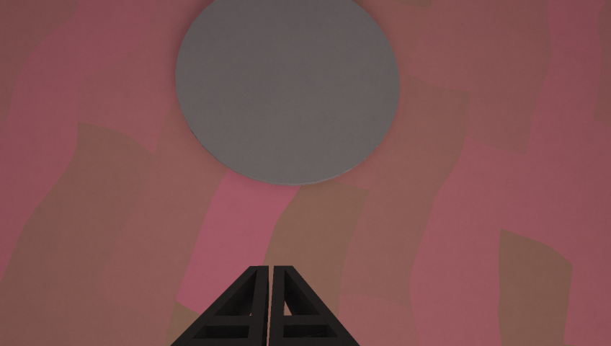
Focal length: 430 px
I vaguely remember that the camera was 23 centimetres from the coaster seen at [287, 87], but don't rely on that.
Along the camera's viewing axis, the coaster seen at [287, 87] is 19 centimetres out.
